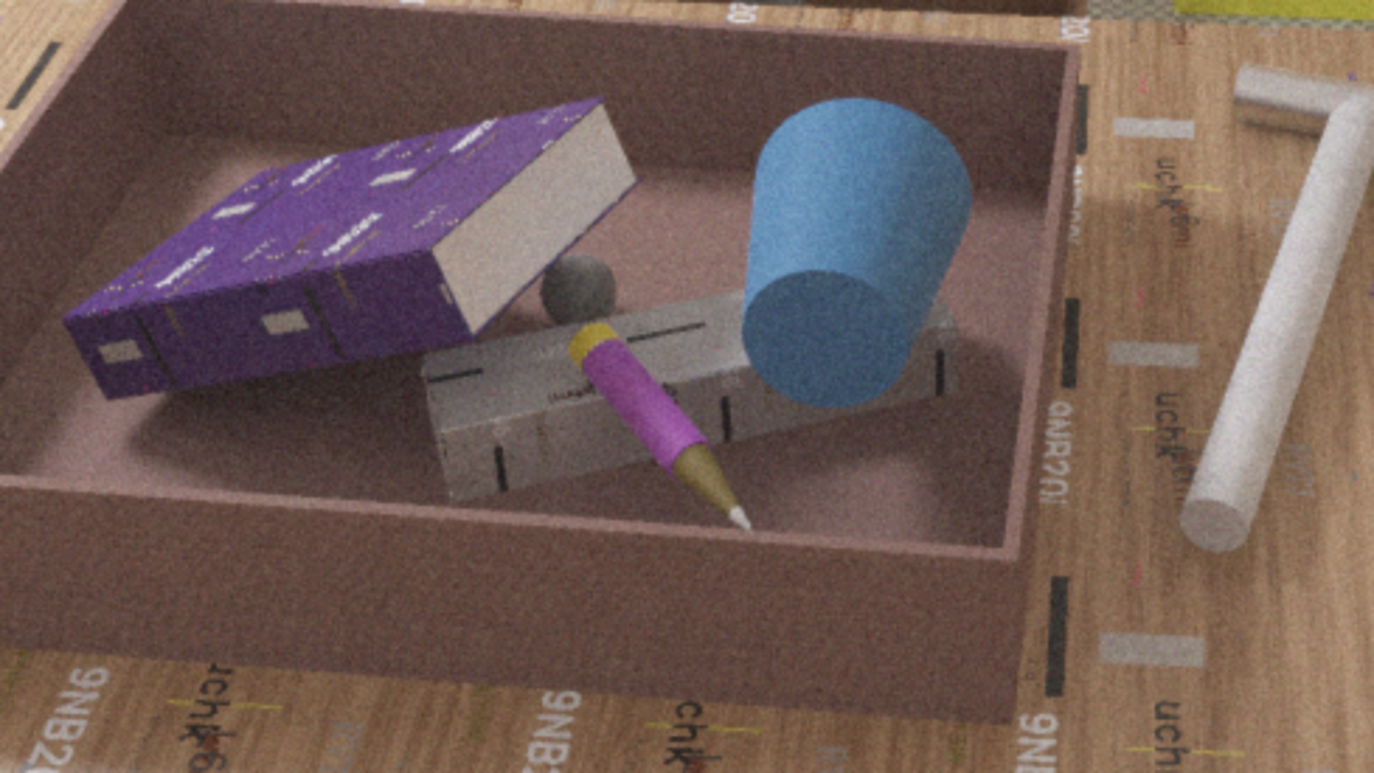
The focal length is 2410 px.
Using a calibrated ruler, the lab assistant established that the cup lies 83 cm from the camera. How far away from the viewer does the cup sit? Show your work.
Distance from the camera = 83.0 cm (given)
No estimate is needed, so the answer is 83.0 cm.
